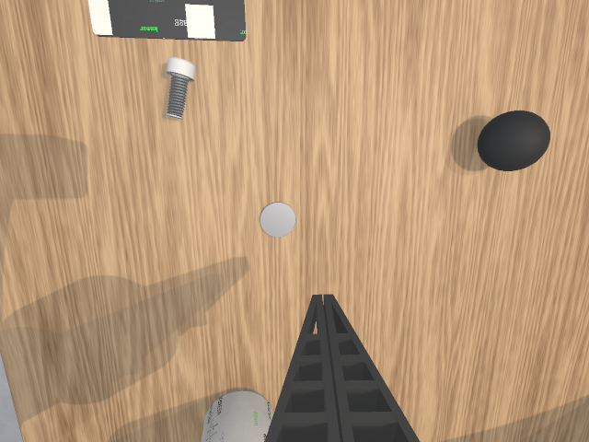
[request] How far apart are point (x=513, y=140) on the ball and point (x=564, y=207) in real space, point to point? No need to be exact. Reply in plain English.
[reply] Roughly 11 cm.
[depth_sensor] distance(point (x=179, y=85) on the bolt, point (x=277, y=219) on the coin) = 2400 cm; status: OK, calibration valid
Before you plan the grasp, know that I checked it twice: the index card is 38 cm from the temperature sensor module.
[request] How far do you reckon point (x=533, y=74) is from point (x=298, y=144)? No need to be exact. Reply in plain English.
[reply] The distance is about 18 cm.
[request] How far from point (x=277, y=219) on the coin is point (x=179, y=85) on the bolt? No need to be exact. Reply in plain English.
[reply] 2400 cm can't be right. It looks like about 10 cm.
